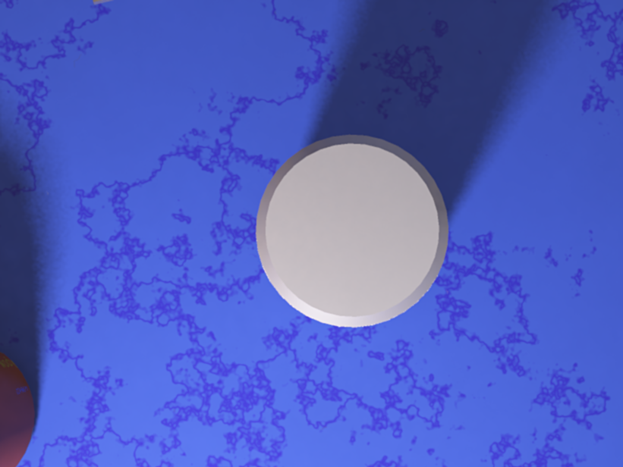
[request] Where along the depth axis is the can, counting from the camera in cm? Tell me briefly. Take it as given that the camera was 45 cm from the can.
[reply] It's 45 cm.
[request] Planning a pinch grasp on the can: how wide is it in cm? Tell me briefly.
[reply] 8.7 cm wide.
